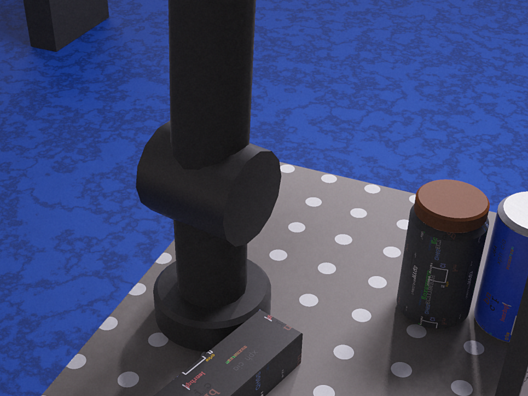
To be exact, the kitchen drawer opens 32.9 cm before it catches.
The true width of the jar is 6.4 cm.
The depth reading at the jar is 66.8 cm.
